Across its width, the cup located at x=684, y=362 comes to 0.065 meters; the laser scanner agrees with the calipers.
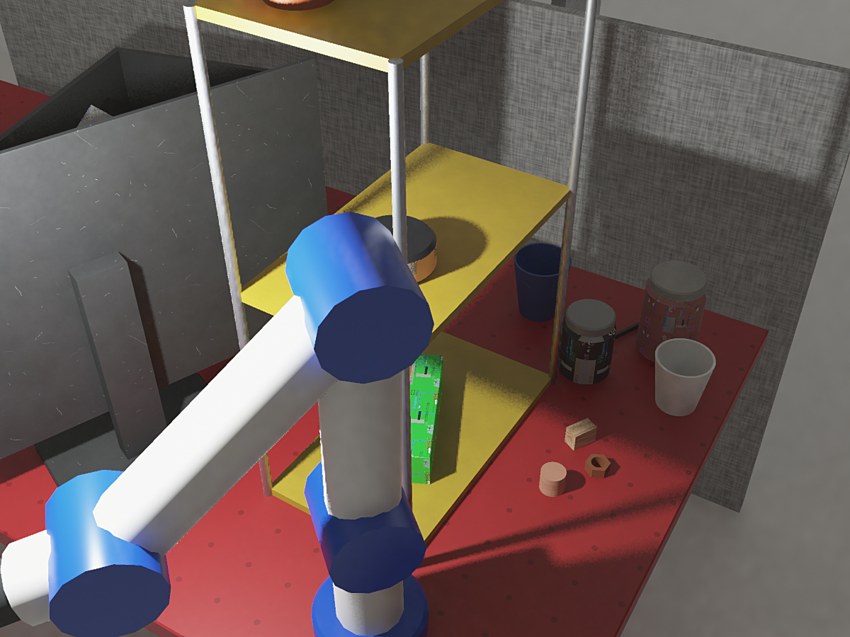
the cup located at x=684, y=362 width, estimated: 0.065 meters
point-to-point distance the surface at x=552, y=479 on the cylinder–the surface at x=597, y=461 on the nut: 0.079 meters
